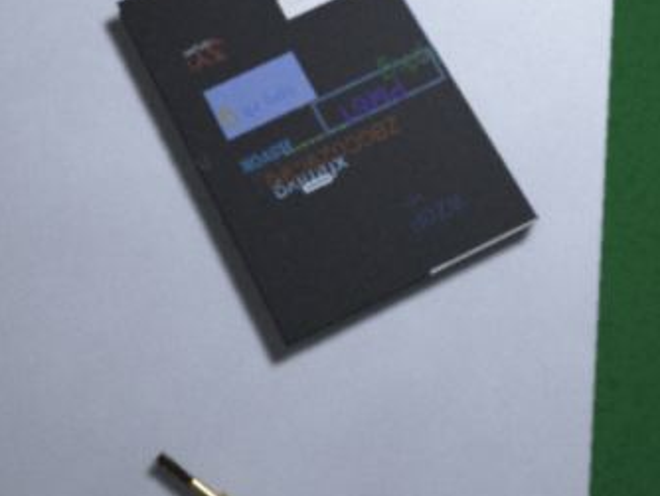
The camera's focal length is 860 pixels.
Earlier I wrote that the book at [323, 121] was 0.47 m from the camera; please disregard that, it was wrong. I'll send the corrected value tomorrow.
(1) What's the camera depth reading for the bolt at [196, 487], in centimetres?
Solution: 38
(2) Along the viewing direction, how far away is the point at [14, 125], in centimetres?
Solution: 41.4
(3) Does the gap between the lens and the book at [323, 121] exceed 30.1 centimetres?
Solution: Yes
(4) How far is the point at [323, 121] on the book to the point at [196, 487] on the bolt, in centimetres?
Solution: 17.8
